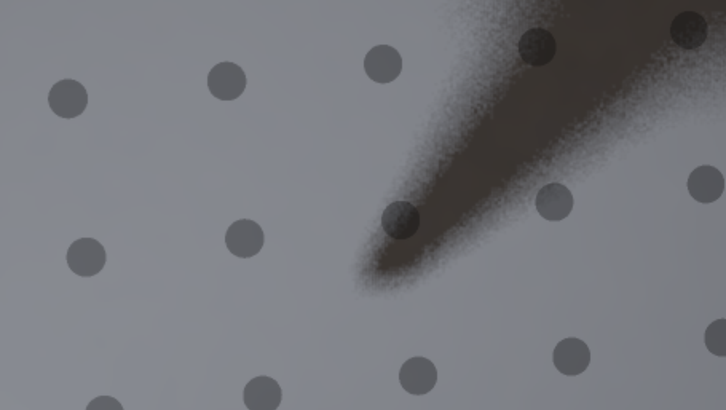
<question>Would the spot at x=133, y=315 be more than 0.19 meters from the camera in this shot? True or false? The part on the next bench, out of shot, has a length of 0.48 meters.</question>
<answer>false</answer>
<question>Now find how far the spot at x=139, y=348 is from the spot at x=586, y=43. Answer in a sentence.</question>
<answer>The 3D distance between the spot at x=586, y=43 and the spot at x=139, y=348 comes to 0.13 meters.</answer>
